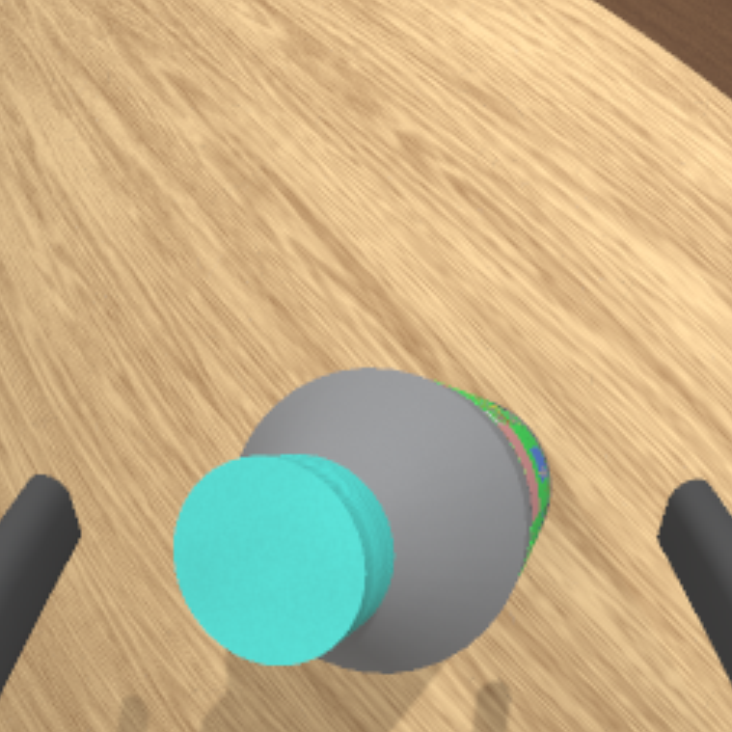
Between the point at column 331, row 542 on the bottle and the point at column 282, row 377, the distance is 6.6 inches.
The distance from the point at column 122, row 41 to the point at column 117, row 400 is 7.6 inches.
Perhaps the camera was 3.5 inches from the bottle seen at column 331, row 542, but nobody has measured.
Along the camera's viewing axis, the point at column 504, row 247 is 8.7 inches out.
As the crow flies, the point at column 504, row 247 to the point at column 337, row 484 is 6.2 inches.
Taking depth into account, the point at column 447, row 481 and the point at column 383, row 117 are 7.1 inches apart.
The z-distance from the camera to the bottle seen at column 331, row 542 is 3.2 inches.
